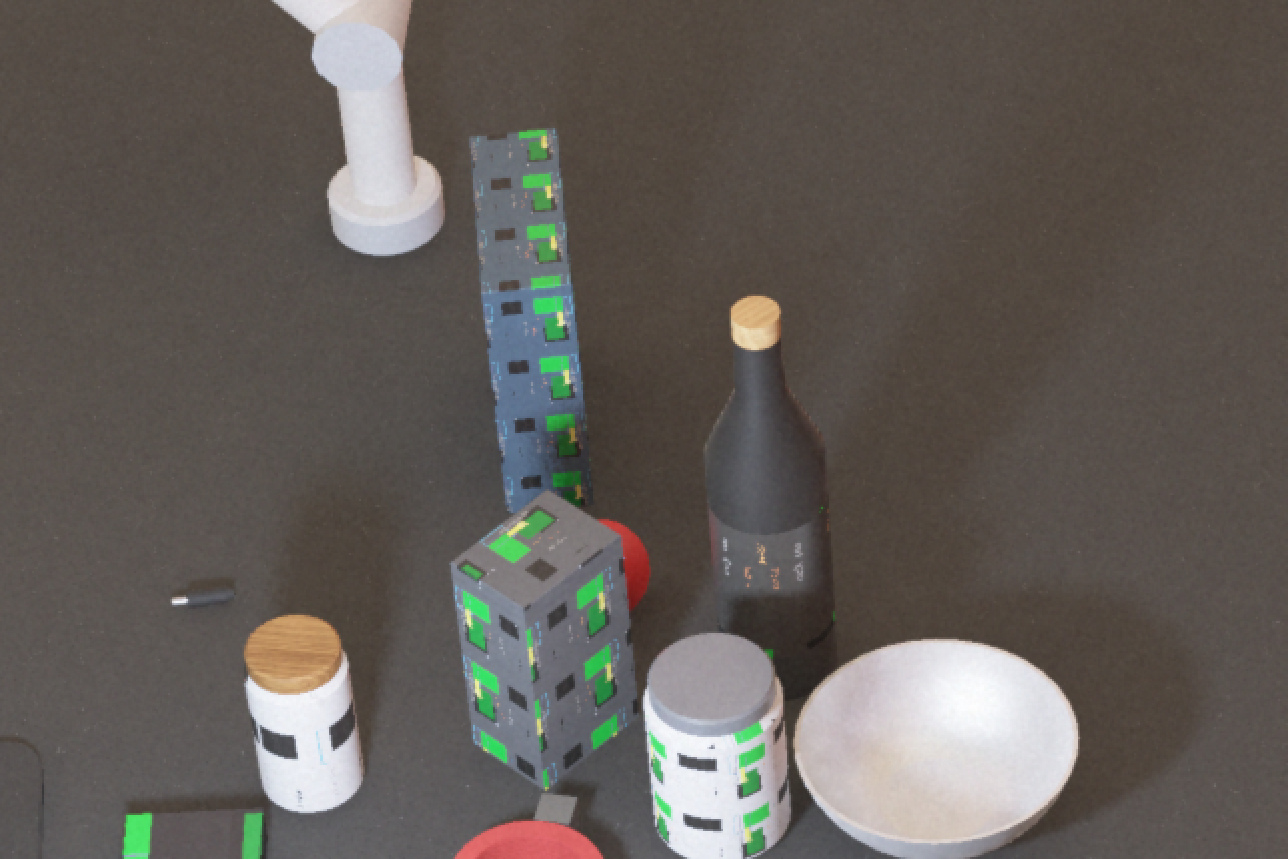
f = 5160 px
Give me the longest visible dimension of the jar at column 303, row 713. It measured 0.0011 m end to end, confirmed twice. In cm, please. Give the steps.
0.0011 m can't be right, so I'll go by the picture.
Distance from the camera: about 326.1 cm
Edge pixels: (286, 615), (318, 809)
Span in pixels = sqrt((318 - 286)^2 + (809 - 615)^2) = 197 px
Physical span = distance from the camera * span in pixels / focal length = 326.1 * 197 / 5160 = 12.4 cm
